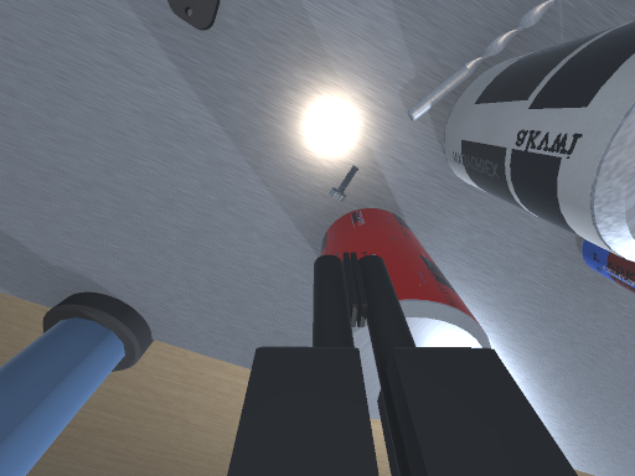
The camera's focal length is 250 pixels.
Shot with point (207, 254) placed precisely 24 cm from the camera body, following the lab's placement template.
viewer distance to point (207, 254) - 24 cm
